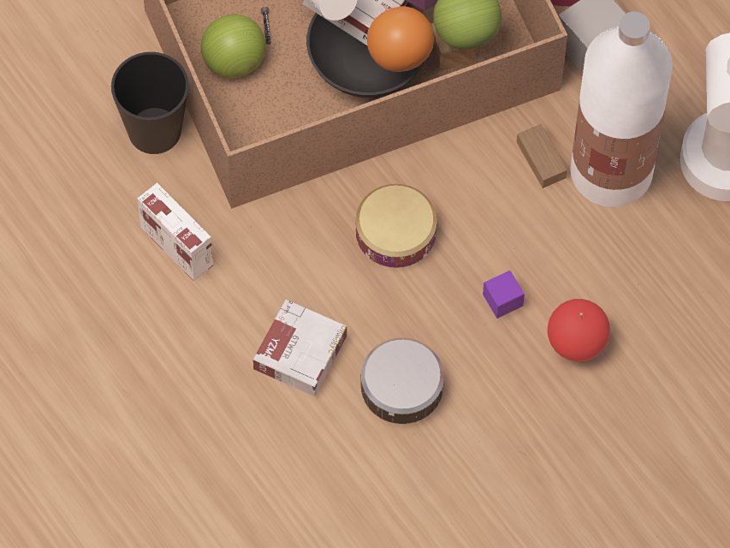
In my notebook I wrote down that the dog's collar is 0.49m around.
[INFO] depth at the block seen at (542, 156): 3.58m.
